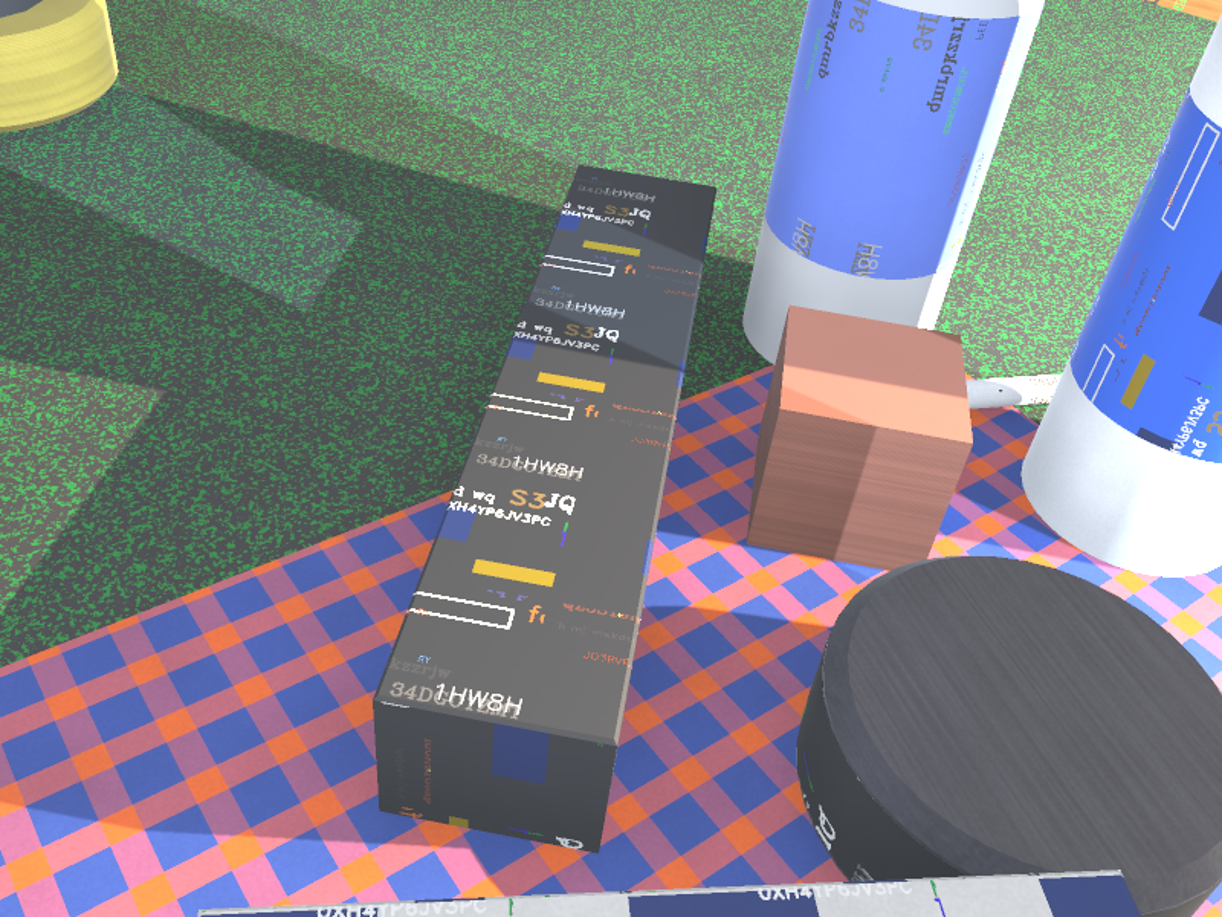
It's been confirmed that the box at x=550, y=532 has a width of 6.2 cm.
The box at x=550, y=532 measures 6.2 cm across.
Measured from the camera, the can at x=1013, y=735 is 30.6 cm away.
